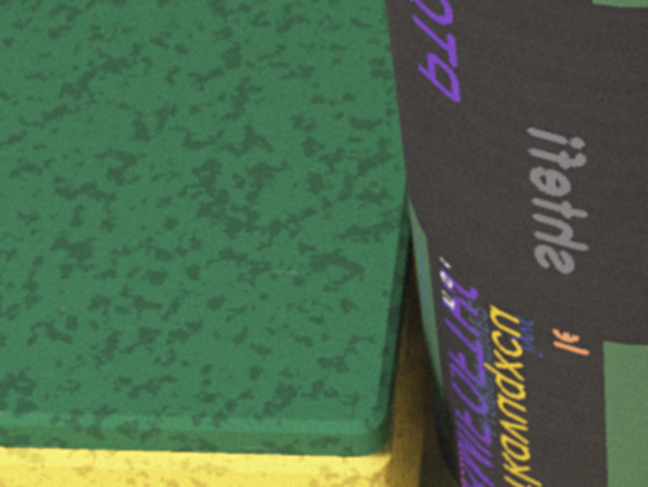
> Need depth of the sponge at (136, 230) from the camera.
approx. 11 inches
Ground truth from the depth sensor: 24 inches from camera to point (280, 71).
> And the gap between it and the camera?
24 inches
